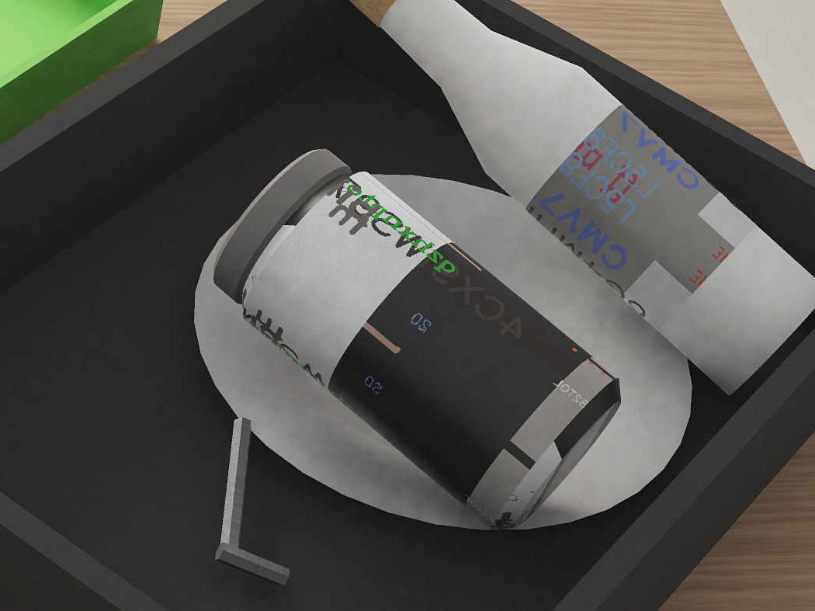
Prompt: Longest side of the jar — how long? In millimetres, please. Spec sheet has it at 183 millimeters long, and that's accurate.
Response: 183 millimeters

